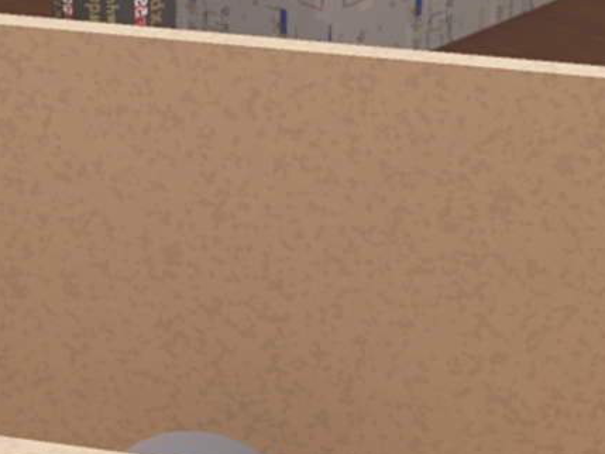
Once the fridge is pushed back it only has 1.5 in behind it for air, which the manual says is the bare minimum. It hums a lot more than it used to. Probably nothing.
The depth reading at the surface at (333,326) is 29 in.
